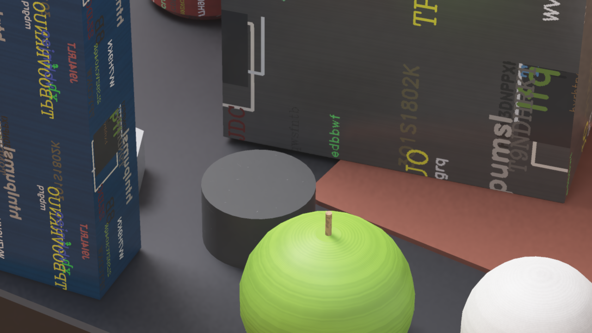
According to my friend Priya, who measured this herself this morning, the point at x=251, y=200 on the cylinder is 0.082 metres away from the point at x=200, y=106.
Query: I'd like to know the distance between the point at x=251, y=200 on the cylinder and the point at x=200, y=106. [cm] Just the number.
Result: 8.2
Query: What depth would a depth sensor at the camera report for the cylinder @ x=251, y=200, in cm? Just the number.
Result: 61.7
